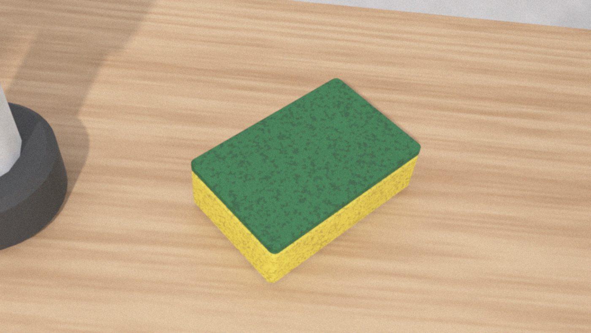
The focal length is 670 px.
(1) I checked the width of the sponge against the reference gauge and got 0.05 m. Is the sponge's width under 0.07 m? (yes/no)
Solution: Yes
